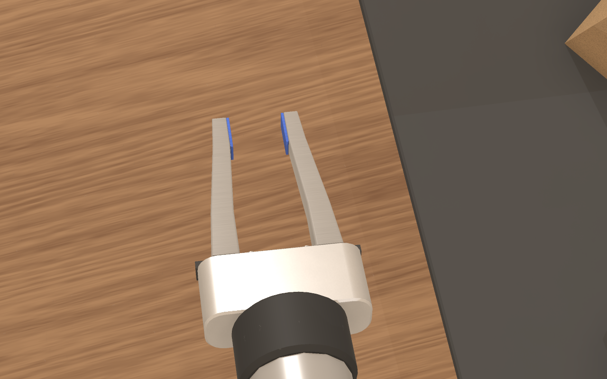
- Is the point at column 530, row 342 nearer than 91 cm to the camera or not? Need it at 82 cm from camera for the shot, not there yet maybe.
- No
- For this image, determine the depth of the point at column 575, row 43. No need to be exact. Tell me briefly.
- Around 106 cm.
